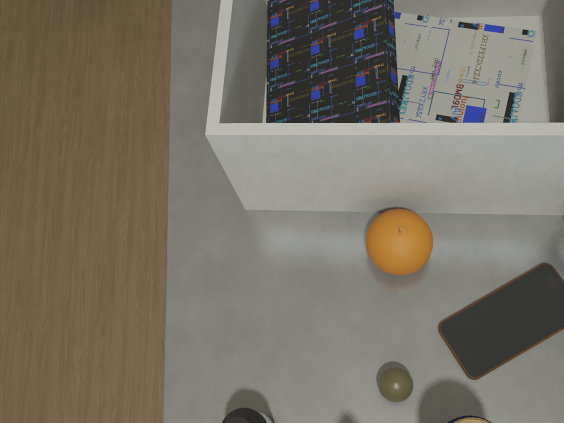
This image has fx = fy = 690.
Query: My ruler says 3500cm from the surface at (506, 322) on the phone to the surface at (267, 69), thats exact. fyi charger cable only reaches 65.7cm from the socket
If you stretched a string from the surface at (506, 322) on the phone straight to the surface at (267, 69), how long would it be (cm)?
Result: That 3500cm doesn't fit this picture. I'd estimate 41.2cm.
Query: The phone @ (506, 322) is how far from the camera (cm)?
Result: Around 79.5cm
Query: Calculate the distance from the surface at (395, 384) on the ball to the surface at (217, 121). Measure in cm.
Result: Around 34.7cm
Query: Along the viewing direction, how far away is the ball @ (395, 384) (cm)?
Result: Around 75.8cm
